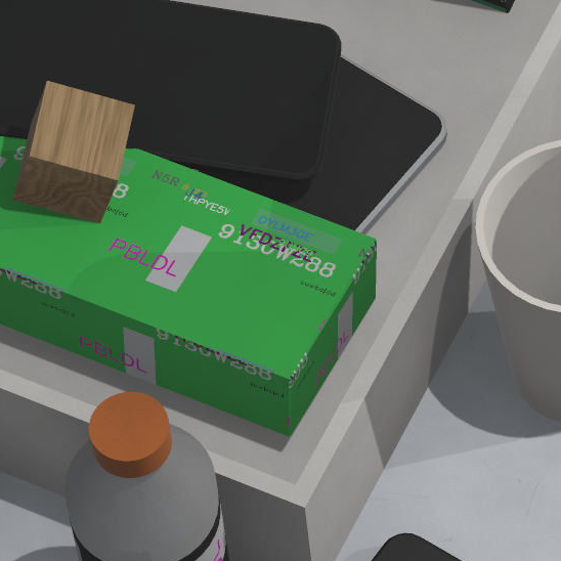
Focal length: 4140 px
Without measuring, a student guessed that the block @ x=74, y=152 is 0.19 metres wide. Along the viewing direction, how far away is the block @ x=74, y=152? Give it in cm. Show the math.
Actual size ~ 3.9 cm
Opposite edges: (26, 139), (121, 165)
Size in pixels = sqrt((121 - 26)**2 + (165 - 139)**2) = 98 px
Depth = focal length * actual size / size in pixels = 4140 * 3.9 / 98 = 164.8 cm
